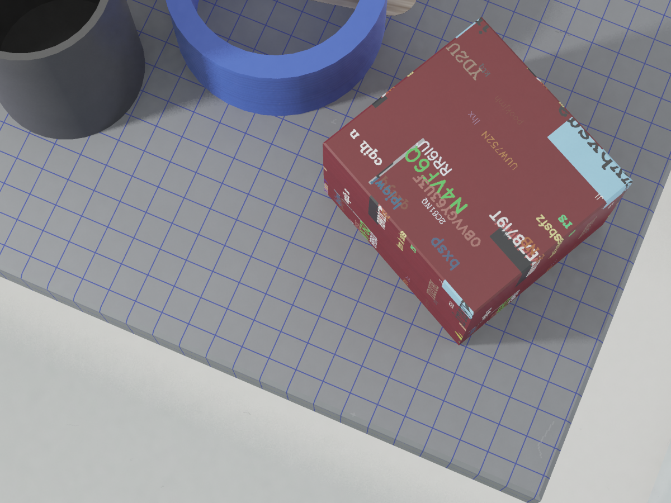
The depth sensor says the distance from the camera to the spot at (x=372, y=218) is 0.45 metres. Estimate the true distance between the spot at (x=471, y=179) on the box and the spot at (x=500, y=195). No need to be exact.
0.01 metres.
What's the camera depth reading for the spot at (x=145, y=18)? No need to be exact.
0.5 metres.
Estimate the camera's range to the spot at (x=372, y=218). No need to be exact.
0.45 metres.
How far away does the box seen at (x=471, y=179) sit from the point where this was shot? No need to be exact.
0.43 metres.
